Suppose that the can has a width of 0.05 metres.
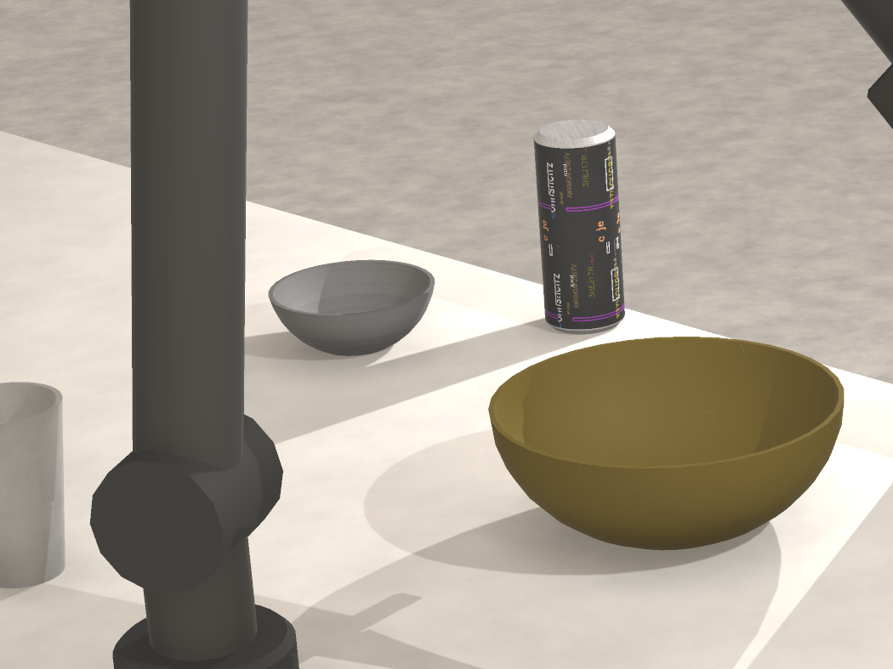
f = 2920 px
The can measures 0.05 metres across.
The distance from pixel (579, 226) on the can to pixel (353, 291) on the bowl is 0.17 metres.
